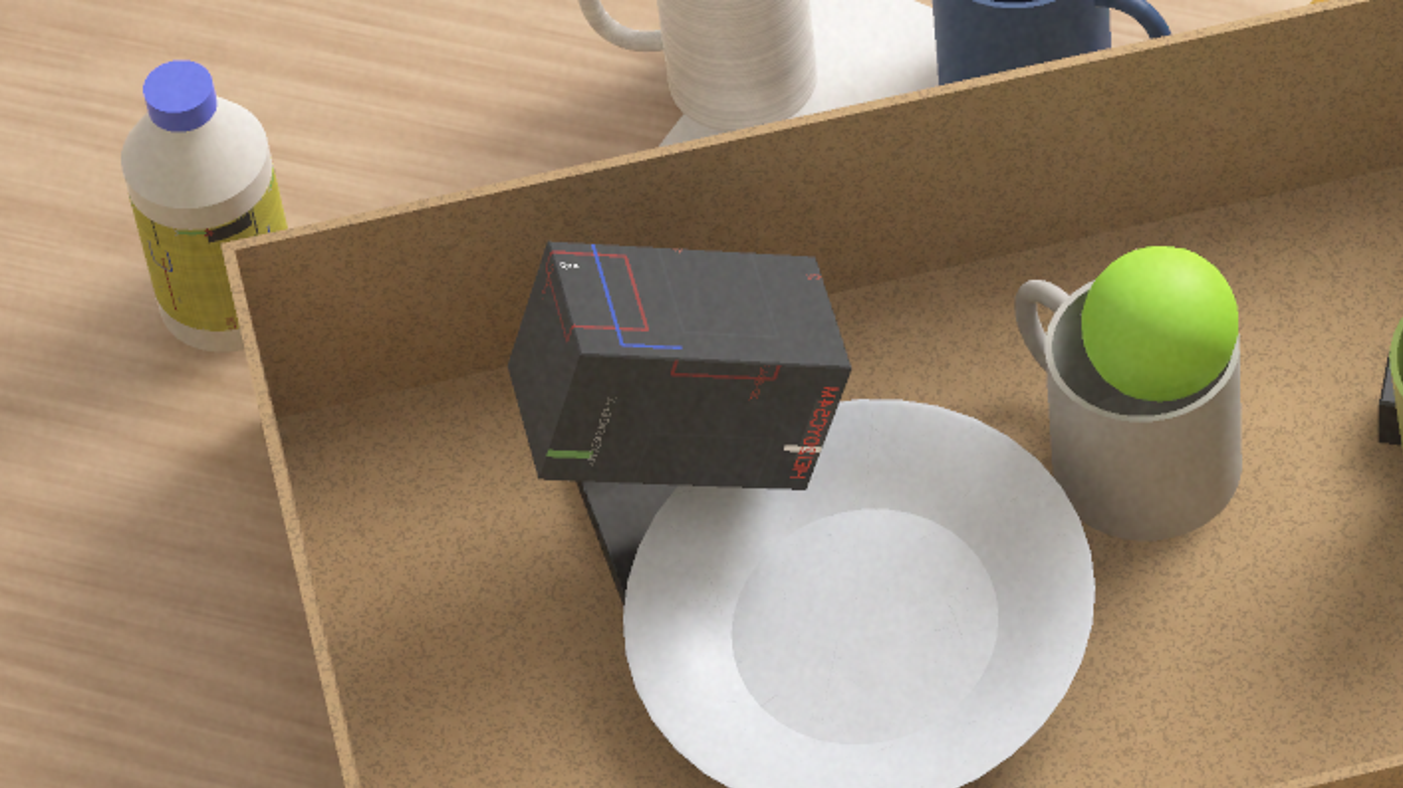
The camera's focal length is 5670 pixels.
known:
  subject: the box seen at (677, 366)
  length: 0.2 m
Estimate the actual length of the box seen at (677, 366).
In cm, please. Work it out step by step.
Actual size ~ 20.0 cm (given)
So the length is 20.0 cm.
